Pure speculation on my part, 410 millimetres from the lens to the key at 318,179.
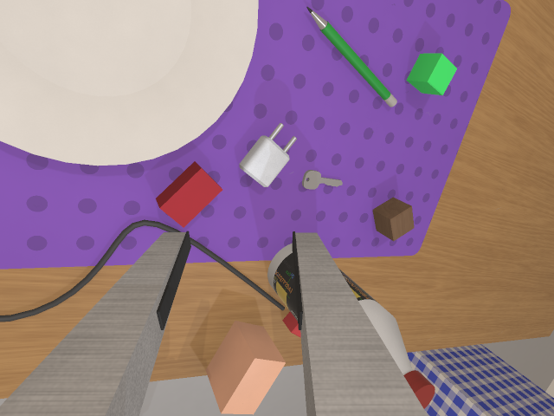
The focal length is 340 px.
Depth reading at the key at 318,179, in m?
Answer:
0.349
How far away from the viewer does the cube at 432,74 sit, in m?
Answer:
0.331
